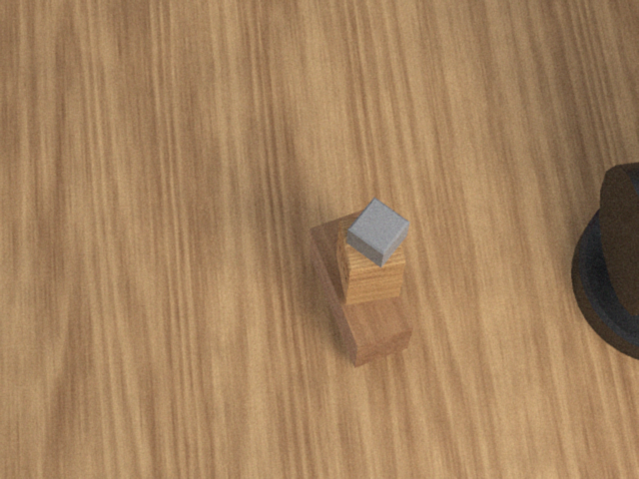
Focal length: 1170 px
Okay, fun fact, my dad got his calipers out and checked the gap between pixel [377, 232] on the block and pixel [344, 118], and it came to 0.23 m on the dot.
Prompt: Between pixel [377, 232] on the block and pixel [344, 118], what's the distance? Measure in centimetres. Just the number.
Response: 23

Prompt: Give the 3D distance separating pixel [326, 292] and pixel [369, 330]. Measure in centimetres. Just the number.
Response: 7.1

